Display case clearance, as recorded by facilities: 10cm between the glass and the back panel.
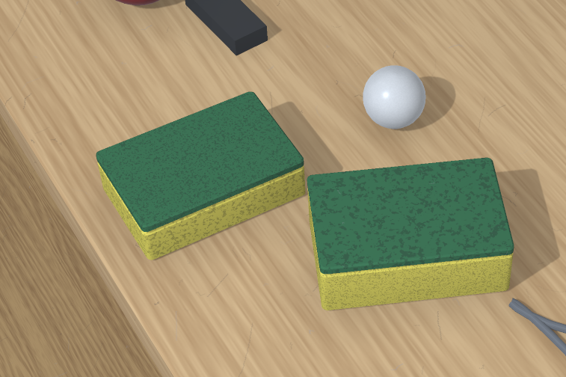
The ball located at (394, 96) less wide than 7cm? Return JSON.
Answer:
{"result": true}
